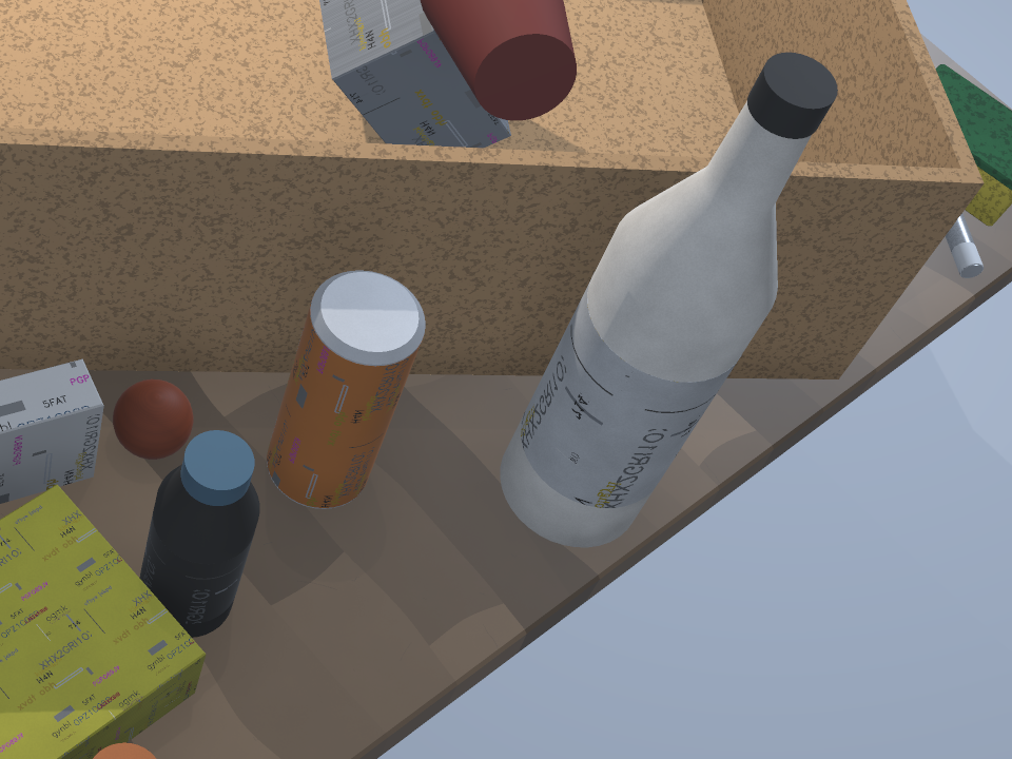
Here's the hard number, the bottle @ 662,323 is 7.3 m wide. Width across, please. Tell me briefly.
I think there's been a mix-up: it looks like 7.3 cm, not 7.3 m.
